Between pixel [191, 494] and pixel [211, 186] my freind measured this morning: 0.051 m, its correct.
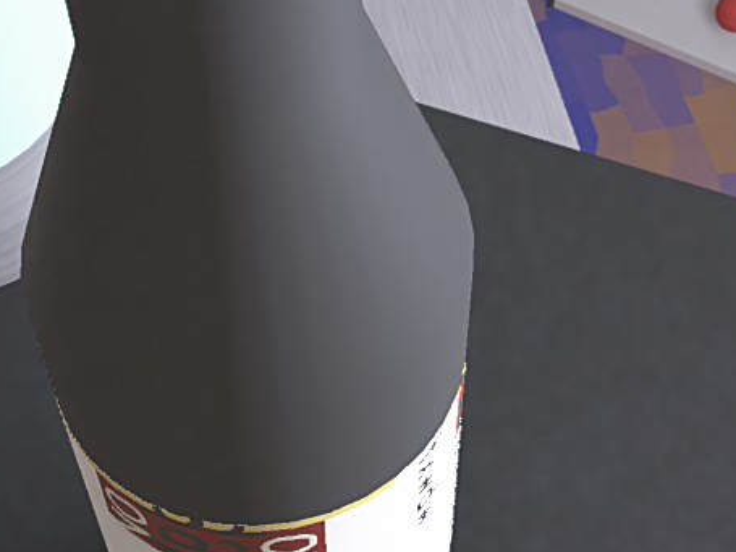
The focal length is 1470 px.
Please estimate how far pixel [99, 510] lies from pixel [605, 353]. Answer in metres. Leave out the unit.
0.159
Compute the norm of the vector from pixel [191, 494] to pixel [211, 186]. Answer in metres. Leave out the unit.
0.051
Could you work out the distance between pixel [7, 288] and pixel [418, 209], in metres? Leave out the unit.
0.206
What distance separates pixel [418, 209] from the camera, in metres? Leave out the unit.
0.175
